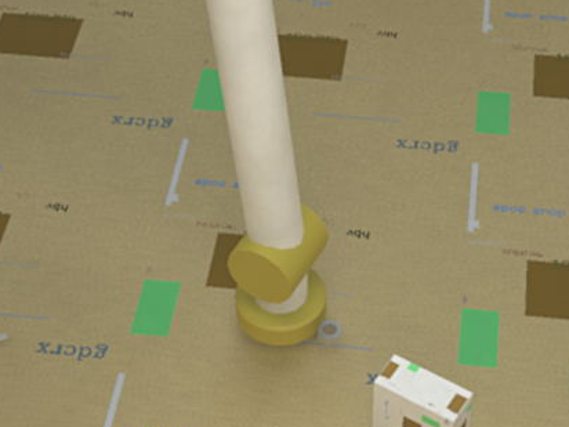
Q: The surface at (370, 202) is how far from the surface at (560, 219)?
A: A straight line from the surface at (560, 219) to the surface at (370, 202) would be 0.24 m long.
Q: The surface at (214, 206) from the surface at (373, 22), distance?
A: Going straight from the surface at (214, 206) to the surface at (373, 22) covers 0.41 m.
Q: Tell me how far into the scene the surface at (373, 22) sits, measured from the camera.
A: Seen from the camera, the surface at (373, 22) lies at a depth of 2 m.
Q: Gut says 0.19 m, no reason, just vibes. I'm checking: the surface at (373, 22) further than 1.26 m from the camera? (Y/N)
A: Y
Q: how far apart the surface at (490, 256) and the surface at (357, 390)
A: Straight-line distance, the surface at (490, 256) to the surface at (357, 390): 0.26 m.
